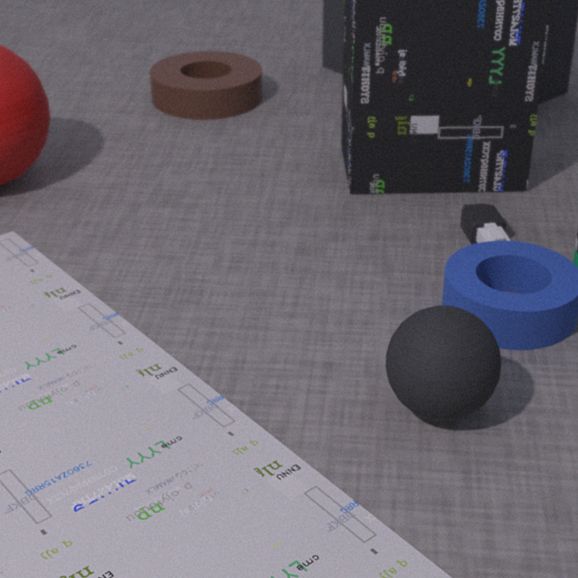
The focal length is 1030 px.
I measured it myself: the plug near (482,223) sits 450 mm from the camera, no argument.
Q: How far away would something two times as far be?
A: 900 mm
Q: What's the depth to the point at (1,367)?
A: 380 mm
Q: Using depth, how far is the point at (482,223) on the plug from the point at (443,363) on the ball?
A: 137 mm
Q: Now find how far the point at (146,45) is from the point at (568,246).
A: 345 mm
